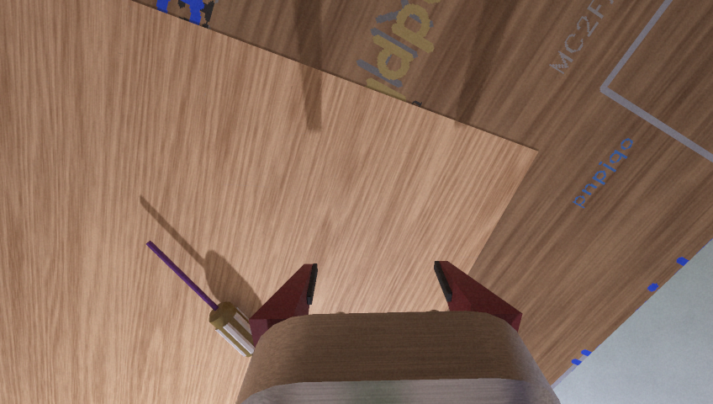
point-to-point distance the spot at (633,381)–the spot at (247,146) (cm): 54
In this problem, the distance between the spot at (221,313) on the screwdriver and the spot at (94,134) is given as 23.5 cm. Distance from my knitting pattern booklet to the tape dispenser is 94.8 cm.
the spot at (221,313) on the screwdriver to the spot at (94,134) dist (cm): 23.5
